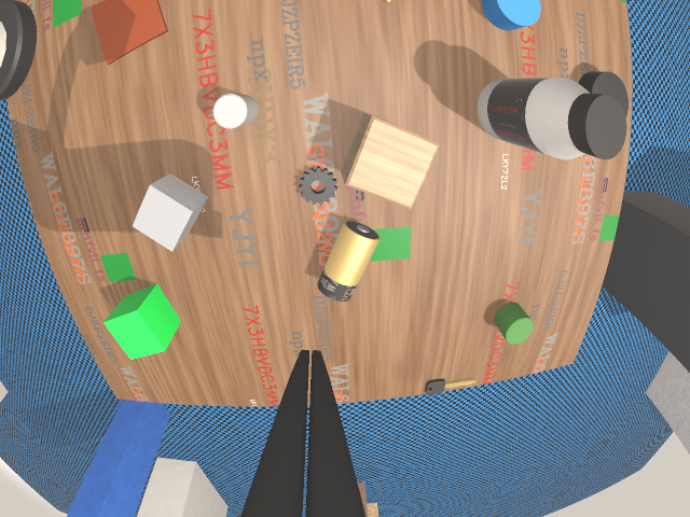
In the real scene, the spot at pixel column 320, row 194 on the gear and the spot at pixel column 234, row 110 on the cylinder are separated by 79 mm, point to point.
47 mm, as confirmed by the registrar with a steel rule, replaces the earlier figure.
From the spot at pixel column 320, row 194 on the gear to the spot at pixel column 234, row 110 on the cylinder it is 47 mm.
